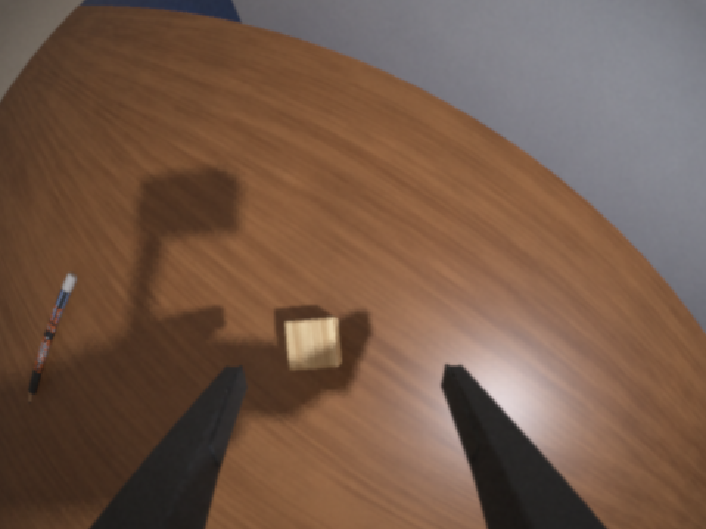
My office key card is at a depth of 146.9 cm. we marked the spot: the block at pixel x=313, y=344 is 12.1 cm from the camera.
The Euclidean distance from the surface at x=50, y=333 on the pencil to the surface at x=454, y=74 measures 58 cm.
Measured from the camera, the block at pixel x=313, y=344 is 12.1 cm away.
